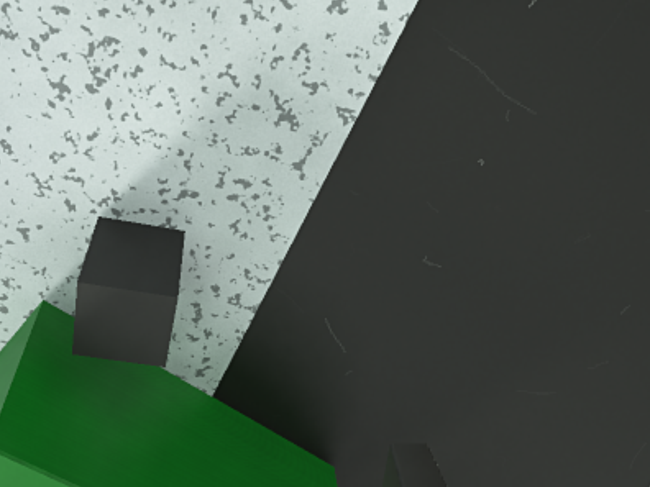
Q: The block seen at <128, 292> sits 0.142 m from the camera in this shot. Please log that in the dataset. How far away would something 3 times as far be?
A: 0.426 m
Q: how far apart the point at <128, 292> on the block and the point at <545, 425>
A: About 0.15 m
